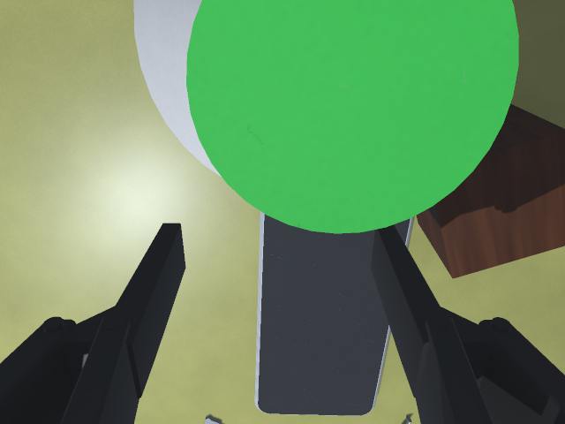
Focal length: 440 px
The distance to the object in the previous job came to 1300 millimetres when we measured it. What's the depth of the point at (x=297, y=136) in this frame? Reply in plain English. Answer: Its depth is about 42 millimetres.
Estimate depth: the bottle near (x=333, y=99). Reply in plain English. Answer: 40 millimetres or so.
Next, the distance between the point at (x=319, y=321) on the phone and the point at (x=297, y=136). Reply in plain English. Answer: approx 208 millimetres
